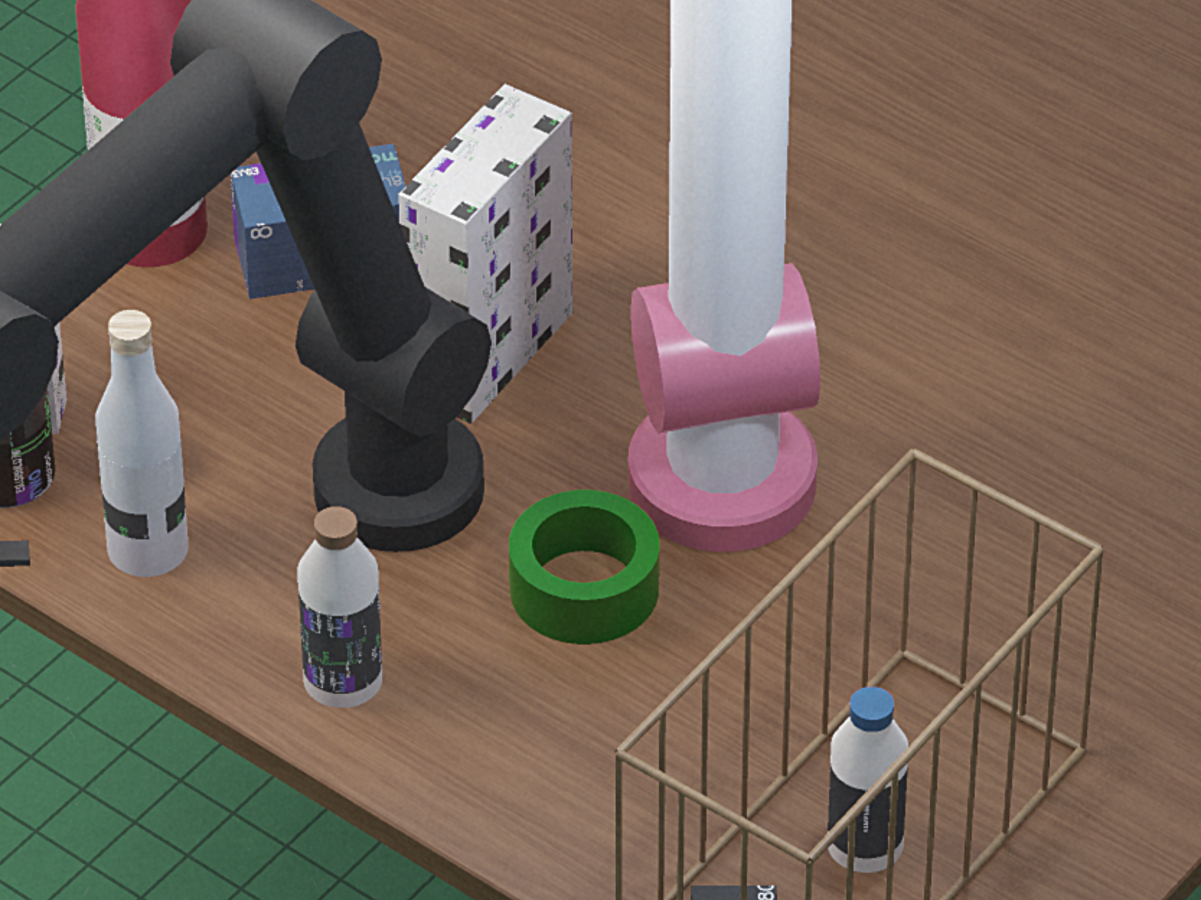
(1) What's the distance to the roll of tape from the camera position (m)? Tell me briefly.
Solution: That's 4.24 meters.
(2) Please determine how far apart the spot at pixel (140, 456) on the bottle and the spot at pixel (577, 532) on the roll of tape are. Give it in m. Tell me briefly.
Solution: It comes to 0.33 meters.
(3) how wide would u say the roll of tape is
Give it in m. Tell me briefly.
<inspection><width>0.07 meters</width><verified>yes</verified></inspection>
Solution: 0.07 meters wide.
